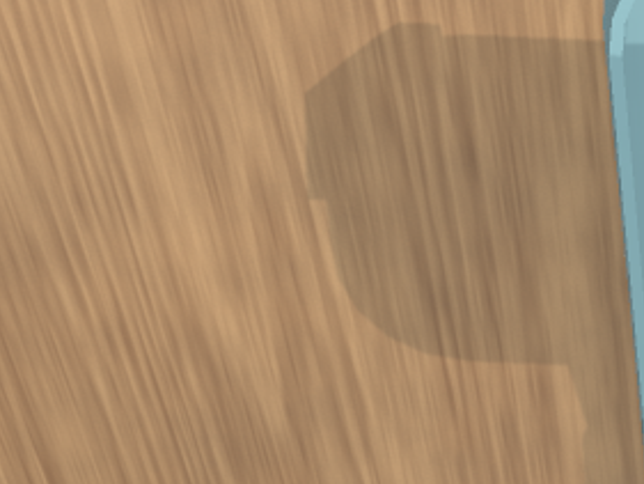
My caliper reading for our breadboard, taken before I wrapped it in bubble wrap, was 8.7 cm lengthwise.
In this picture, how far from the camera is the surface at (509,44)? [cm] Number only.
39.8

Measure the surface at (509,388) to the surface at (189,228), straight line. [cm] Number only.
12.2

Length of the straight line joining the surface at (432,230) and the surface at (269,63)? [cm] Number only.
7.6

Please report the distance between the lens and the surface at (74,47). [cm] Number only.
41.4

